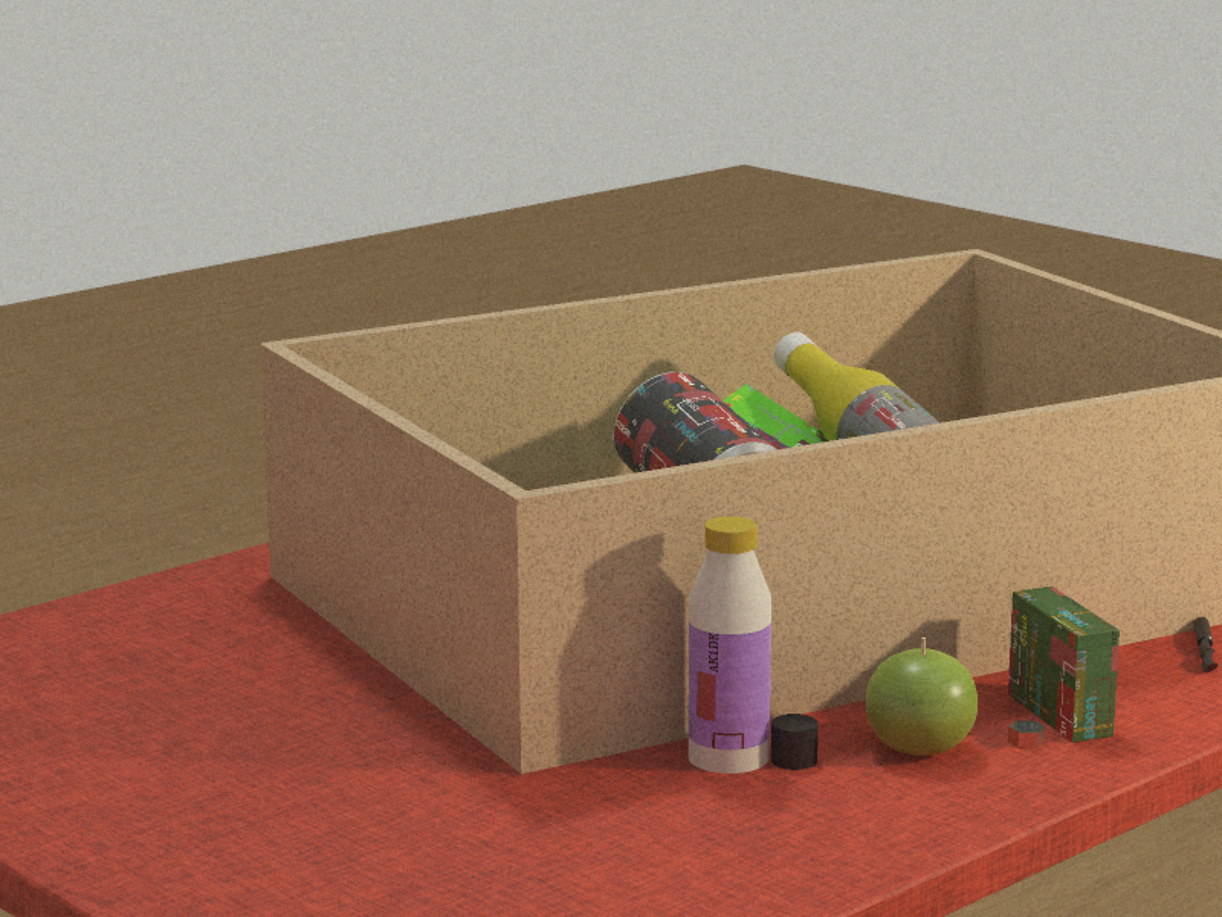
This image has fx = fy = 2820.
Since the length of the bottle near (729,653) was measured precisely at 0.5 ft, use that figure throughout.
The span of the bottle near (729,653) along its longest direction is 0.5 ft.
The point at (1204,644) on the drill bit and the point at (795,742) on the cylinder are 1.1 ft apart.
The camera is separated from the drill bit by 6 ft.
